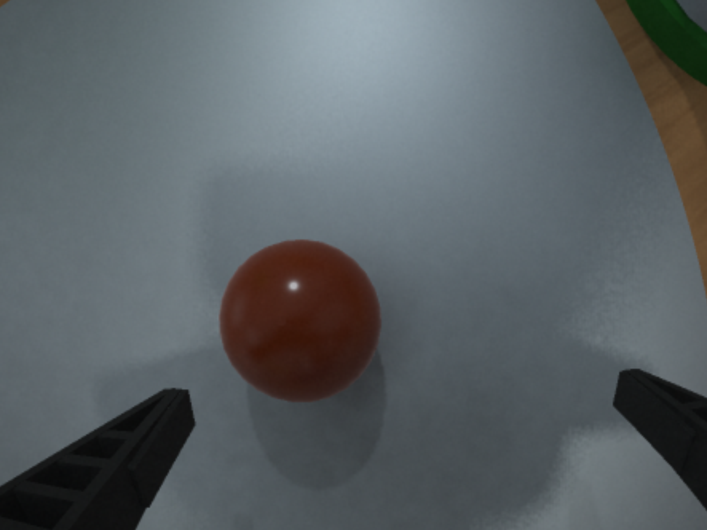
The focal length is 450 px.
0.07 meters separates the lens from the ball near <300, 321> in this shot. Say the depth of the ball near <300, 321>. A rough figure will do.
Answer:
0.07 meters
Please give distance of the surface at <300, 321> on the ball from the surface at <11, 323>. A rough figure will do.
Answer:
approx. 0.1 meters
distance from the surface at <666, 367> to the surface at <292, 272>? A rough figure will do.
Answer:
approx. 0.09 meters
